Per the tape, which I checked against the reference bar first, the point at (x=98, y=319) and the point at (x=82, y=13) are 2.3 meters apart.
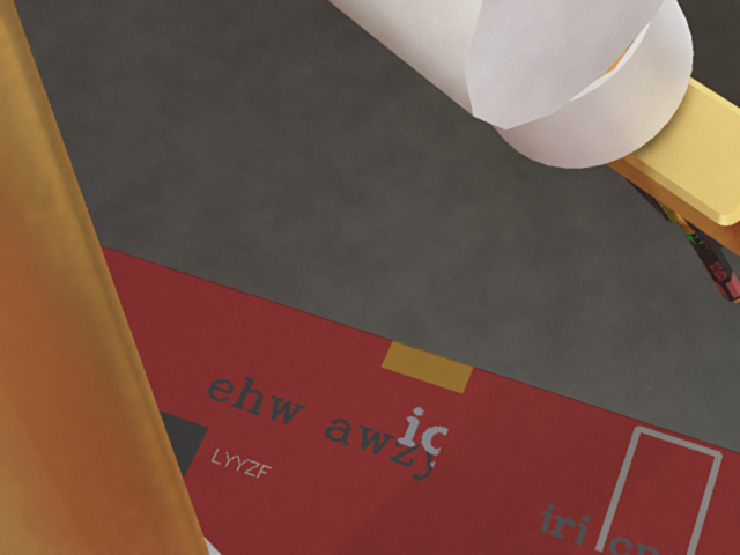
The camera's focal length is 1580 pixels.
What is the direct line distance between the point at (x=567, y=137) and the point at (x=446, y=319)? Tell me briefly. The straight-line distance between the point at (x=567, y=137) and the point at (x=446, y=319) is 1.682 meters.
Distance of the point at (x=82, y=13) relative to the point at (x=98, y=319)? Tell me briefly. As the crow flies, the point at (x=98, y=319) to the point at (x=82, y=13) is 2.3 meters.
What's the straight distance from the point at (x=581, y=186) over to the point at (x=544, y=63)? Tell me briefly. The straight-line distance between the point at (x=581, y=186) and the point at (x=544, y=63) is 1.94 meters.
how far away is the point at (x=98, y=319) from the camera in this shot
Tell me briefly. The depth of the point at (x=98, y=319) is 0.4 meters.
